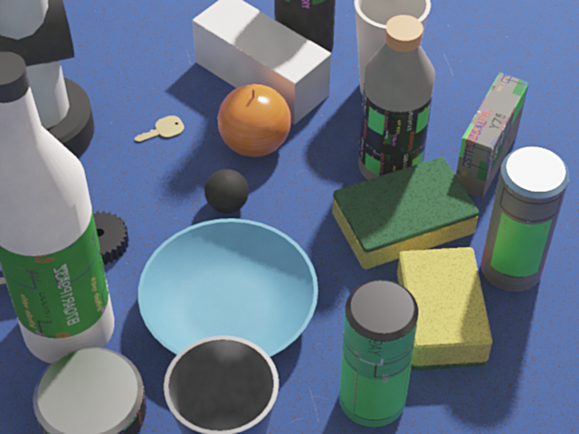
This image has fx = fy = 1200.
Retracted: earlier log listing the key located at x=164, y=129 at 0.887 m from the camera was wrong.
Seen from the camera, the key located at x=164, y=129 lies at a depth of 1.139 m.
